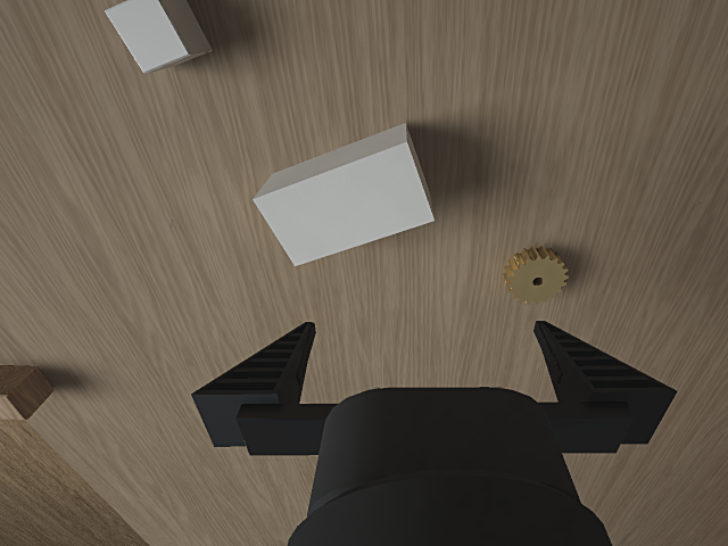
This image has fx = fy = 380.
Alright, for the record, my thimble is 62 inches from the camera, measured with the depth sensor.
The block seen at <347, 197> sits 8 inches from the camera.
